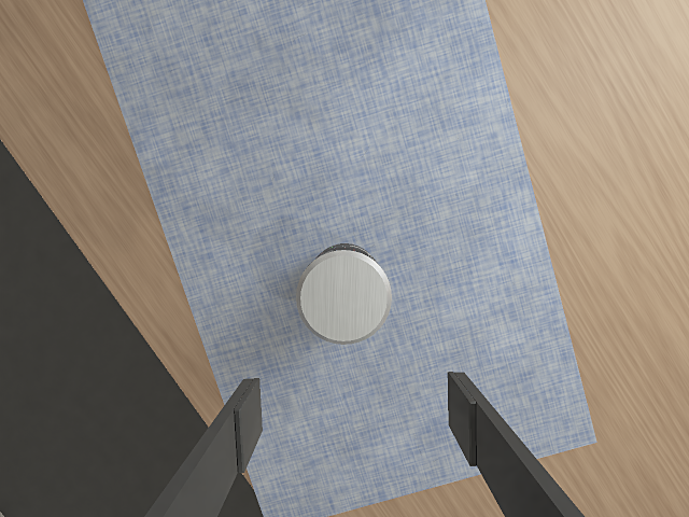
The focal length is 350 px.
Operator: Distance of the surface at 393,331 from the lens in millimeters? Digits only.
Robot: 380
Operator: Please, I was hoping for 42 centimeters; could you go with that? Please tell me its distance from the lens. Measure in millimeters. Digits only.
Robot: 380
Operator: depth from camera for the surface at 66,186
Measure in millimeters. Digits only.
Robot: 371
